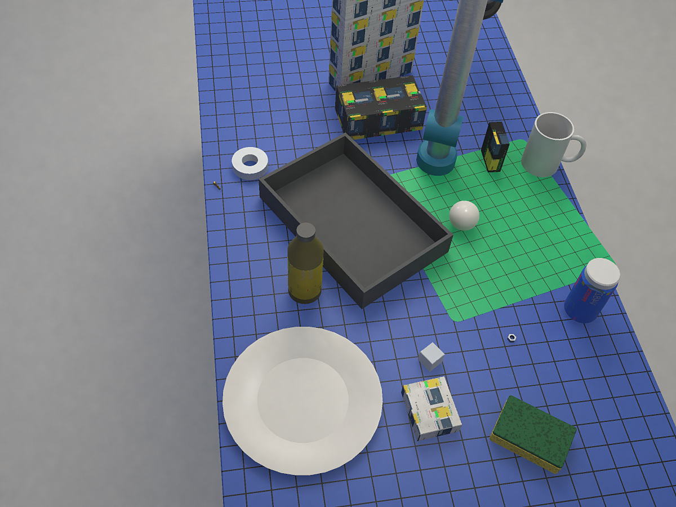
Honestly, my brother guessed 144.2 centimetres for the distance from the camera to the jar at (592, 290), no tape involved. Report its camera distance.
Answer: 121.3 centimetres
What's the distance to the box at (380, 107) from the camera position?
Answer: 149.3 centimetres
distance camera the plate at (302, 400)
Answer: 118.3 centimetres
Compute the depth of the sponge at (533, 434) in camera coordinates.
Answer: 113.8 centimetres
